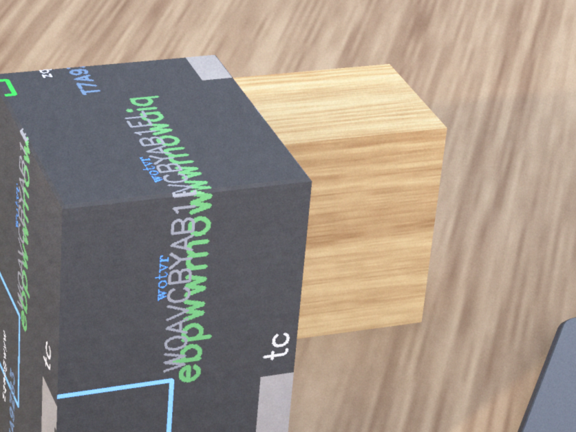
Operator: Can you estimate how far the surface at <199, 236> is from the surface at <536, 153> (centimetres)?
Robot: 33.6
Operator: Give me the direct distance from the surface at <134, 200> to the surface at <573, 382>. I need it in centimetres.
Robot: 21.8
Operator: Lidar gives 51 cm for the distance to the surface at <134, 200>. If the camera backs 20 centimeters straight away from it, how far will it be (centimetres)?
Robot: 71
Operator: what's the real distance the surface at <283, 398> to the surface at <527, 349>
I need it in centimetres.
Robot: 16.8
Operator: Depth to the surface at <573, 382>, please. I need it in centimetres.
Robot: 67.4
